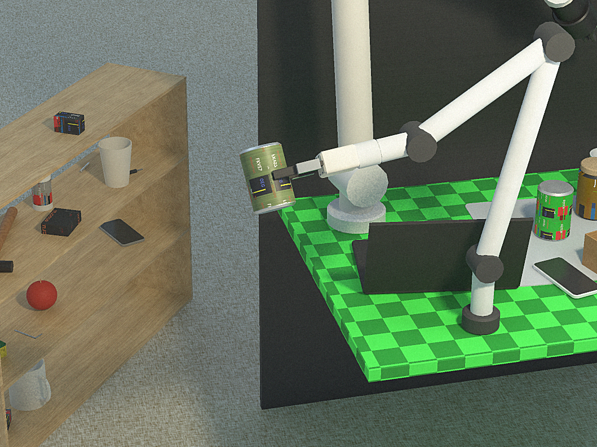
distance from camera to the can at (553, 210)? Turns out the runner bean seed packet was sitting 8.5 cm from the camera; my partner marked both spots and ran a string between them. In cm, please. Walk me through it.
Actual size ≈ 12.4 cm
Endpoints: (550, 240), (556, 180)
Size in the image = √((556 - 550)² + (240 - 180)²) = 60 px
Focal length ≈ 1510 px
Distance from the camera = focal length × actual size / size in the image = 1510 × 12.4 / 60 = 312.1 cm
